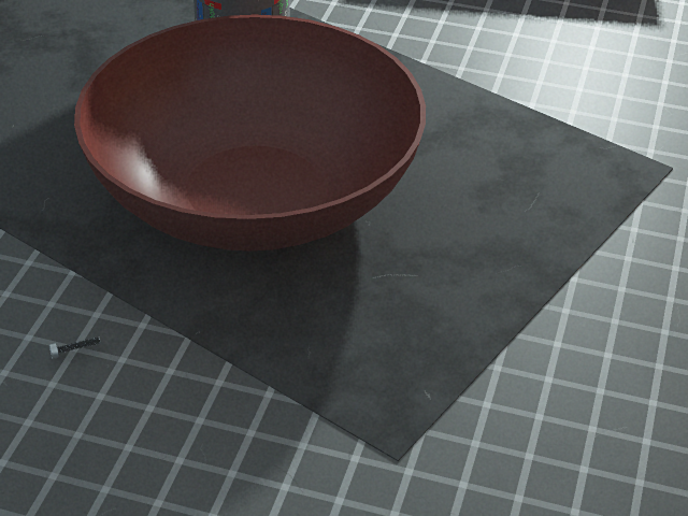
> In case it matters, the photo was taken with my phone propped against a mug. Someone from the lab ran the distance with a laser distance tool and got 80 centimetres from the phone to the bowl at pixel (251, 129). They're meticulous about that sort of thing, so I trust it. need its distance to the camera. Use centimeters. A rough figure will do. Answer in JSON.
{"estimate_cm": 80}
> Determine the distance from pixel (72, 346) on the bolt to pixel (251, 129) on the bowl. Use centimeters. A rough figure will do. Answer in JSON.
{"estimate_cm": 20}
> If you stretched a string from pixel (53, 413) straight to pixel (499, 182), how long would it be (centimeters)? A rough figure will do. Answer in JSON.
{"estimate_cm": 29}
